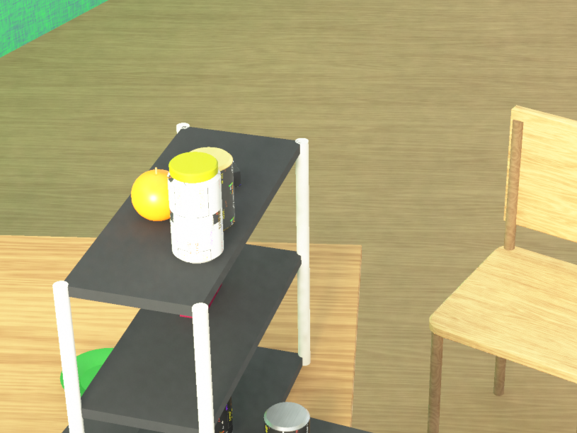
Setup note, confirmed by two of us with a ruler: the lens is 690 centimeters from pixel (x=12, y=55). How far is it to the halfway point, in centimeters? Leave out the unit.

345

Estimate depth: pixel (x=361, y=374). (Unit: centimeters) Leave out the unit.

478

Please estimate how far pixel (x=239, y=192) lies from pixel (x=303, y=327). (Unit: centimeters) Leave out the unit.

48

